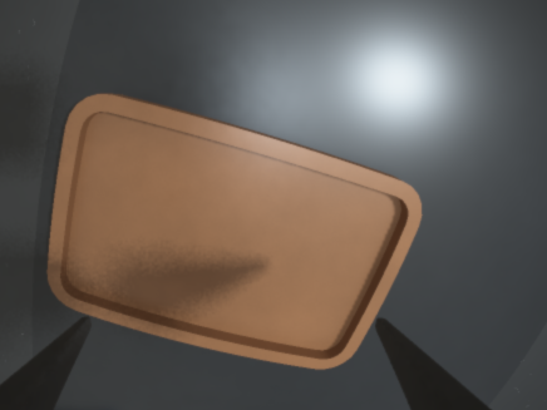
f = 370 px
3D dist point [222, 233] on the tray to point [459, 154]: 12.1 centimetres
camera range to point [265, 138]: 14.2 centimetres
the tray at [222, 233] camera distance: 16 centimetres
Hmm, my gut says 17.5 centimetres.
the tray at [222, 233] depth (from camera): 16 centimetres
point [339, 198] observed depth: 16.1 centimetres
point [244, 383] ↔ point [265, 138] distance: 13.9 centimetres
